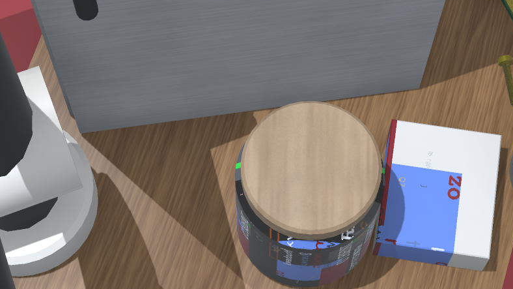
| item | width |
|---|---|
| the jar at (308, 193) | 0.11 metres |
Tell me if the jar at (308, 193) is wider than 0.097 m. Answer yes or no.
Yes
